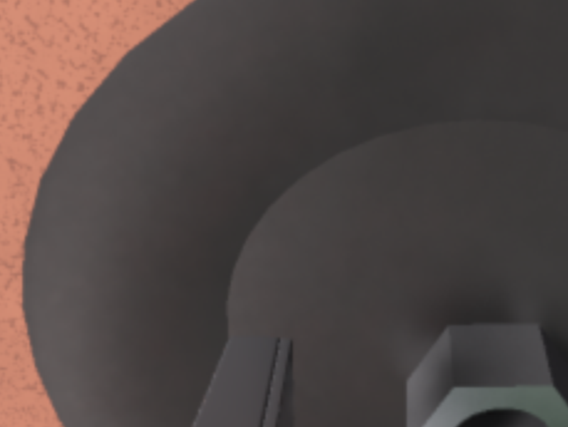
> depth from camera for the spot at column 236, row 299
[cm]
19 cm
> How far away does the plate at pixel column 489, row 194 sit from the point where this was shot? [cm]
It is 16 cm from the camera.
16 cm
